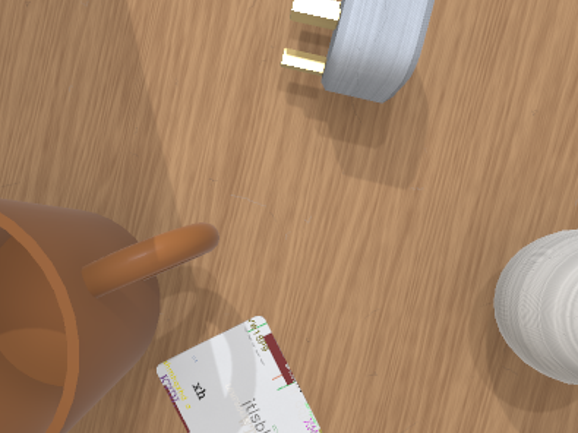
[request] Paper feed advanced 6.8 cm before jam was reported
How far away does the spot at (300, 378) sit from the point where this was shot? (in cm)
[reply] 20.2 cm
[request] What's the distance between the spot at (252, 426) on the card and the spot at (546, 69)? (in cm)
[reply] 19.7 cm
